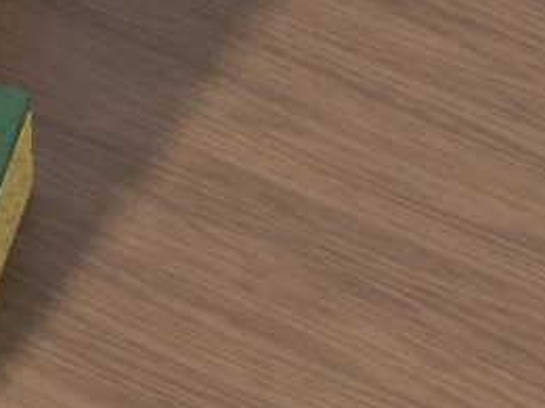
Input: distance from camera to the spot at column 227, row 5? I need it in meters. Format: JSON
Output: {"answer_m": 2.2}
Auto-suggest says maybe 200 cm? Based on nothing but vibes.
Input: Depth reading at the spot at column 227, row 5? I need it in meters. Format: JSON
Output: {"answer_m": 2.2}
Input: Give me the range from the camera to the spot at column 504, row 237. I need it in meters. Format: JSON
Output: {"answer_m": 2.12}
